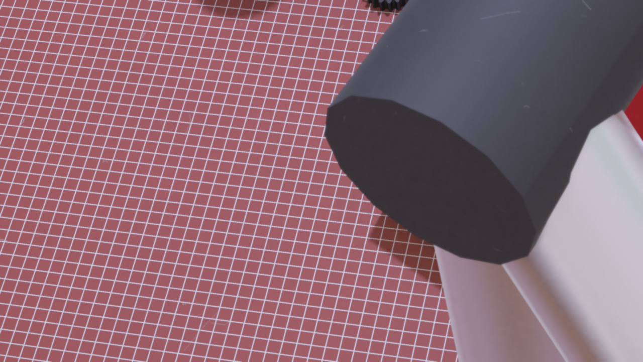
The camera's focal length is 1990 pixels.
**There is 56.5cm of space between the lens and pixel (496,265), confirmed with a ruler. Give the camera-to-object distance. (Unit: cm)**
The z-distance from the camera to pixel (496,265) is 56.5cm.

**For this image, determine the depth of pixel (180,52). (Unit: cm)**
In camera coordinates, pixel (180,52) has a depth of 98.4cm.

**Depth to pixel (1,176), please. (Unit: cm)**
Relative to the camera, pixel (1,176) sits at a depth of 95.5cm.

